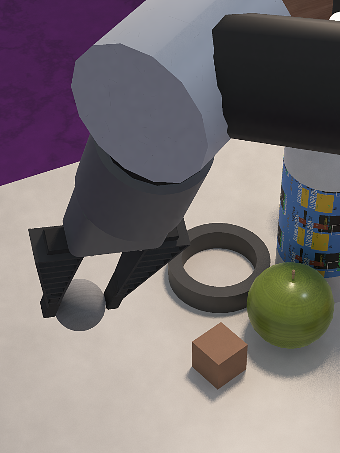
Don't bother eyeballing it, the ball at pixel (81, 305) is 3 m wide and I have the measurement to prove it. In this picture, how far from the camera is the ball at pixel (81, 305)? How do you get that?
3 m can't be right, so I'll go by the picture.
Physical size ≈ 3.4 cm
Opposite edges: (62, 297), (103, 315)
Size in the image = √((103 − 62)² + (315 − 297)²) = 45 px
Focal length ≈ 1210 px
Depth = focal length × physical size ÷ size in the image = 1210 × 3.4 ÷ 45 = 91.4 cm
